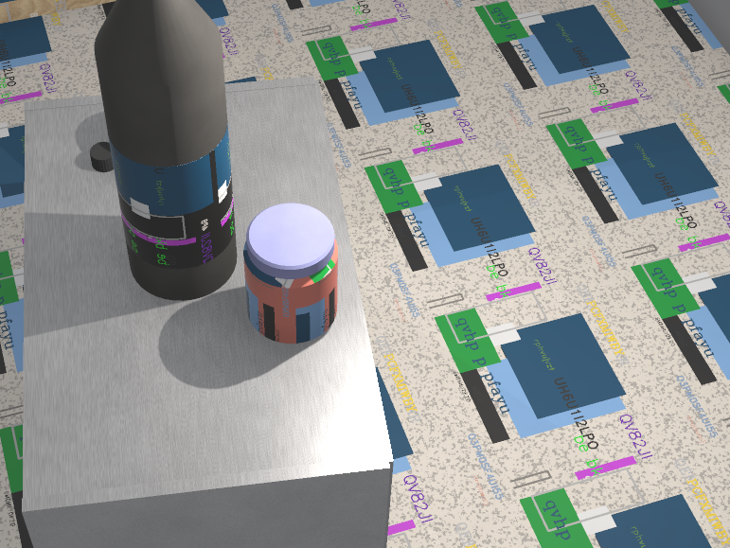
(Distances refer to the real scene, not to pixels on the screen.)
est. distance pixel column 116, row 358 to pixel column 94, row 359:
17mm.
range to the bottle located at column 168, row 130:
938mm.
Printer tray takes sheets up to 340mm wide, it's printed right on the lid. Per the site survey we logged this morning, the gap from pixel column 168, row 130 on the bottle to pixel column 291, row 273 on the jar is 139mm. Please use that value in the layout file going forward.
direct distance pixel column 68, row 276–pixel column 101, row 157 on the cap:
121mm.
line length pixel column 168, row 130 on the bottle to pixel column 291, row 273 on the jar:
139mm.
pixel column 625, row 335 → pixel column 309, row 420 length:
493mm.
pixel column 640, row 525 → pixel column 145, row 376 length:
500mm.
